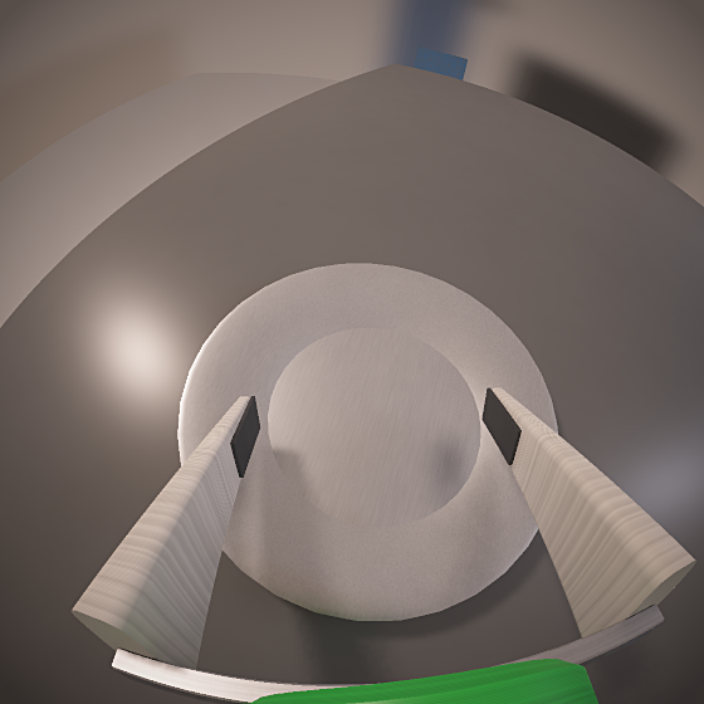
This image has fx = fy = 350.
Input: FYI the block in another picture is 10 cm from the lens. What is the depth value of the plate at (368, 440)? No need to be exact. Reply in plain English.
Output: The plate at (368, 440) sits 17 cm from the camera.
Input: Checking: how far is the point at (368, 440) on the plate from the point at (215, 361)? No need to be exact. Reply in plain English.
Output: Going straight from the point at (368, 440) on the plate to the point at (215, 361) covers 9 cm.
